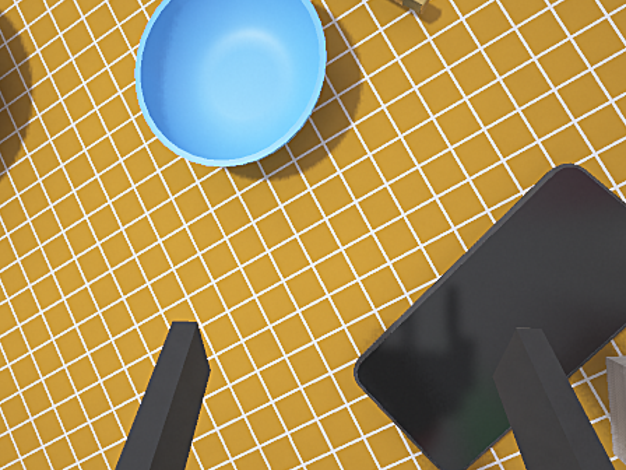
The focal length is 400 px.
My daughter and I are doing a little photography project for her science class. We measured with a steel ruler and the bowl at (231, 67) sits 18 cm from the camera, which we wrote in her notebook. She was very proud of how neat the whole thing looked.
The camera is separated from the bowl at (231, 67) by 18 cm.
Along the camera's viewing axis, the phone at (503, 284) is 14.9 cm out.
